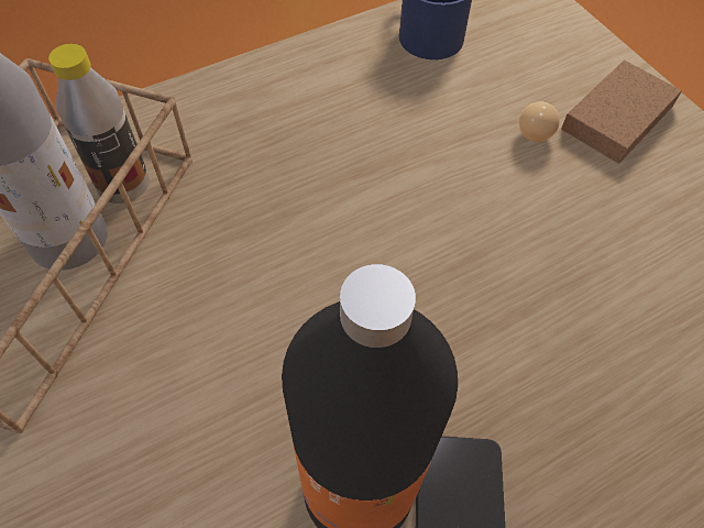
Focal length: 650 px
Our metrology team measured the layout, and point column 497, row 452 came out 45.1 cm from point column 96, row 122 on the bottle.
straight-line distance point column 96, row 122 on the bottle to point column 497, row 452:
45.1 cm
